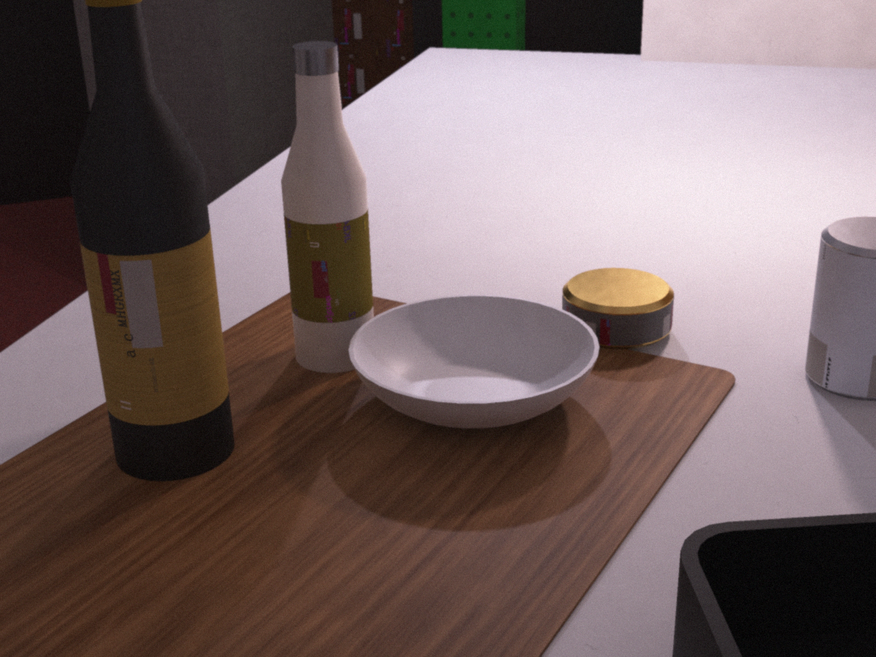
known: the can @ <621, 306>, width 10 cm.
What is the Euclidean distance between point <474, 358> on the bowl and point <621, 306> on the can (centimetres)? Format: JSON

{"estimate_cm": 14.1}

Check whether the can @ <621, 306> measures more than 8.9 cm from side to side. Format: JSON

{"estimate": true}

